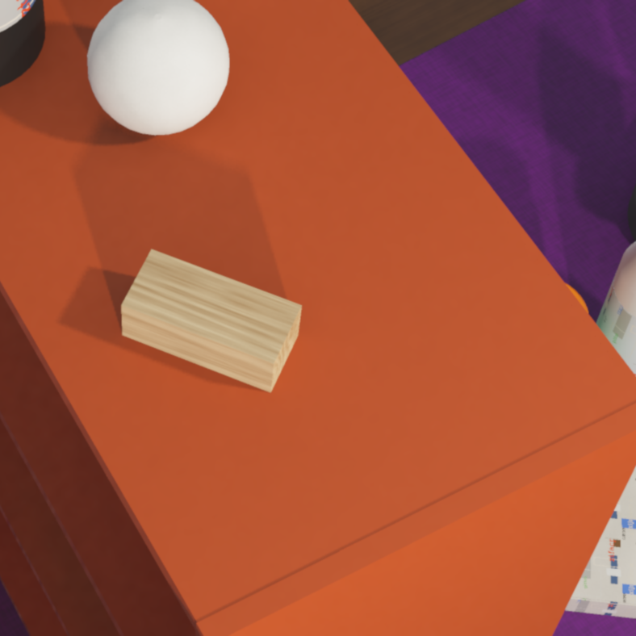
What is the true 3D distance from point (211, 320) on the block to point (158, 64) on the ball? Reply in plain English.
The distance is about 4.8 inches.
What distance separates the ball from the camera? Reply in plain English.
I'd estimate 32.9 inches.
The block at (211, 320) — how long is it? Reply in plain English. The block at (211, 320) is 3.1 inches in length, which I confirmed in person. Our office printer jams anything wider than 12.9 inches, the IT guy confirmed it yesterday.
The stated value is 3.1 inches.
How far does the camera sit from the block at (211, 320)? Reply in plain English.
The depth is 33.3 inches.
